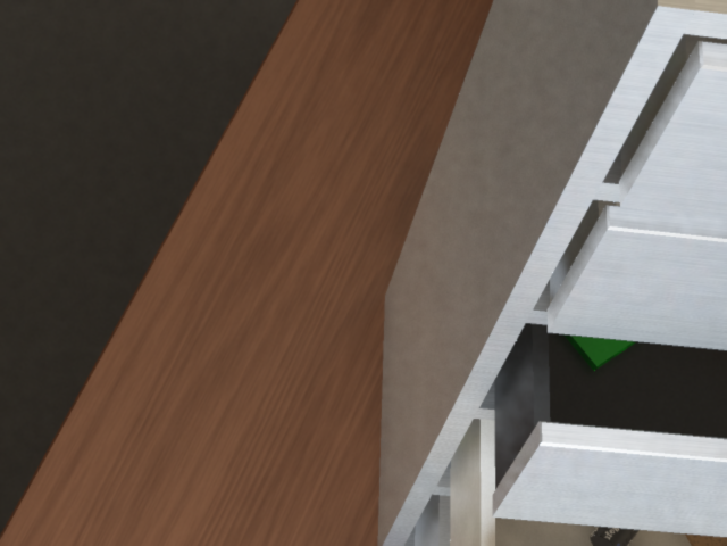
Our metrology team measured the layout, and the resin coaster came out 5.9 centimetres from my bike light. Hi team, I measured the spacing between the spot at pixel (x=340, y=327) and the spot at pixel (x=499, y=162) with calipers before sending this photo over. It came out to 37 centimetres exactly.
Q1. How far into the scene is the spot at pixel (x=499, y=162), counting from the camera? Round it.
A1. ~84 centimetres.

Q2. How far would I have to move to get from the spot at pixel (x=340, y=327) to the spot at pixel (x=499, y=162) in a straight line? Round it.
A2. 37 centimetres.

